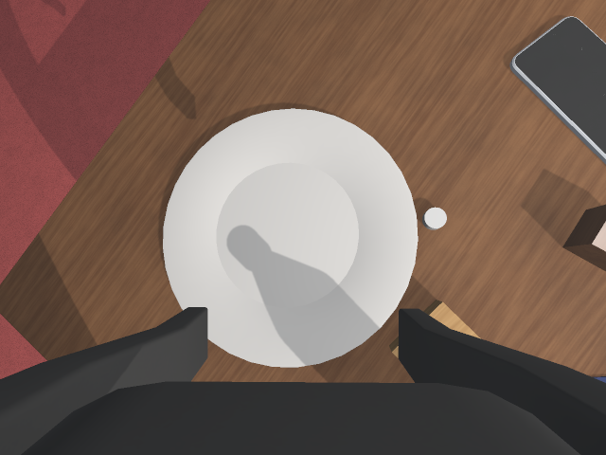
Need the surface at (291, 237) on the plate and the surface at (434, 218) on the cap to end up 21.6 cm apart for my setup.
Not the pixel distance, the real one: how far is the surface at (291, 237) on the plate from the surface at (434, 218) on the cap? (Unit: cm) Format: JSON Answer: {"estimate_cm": 13.8}
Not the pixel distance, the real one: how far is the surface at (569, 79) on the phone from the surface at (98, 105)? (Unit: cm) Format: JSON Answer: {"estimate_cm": 165.1}
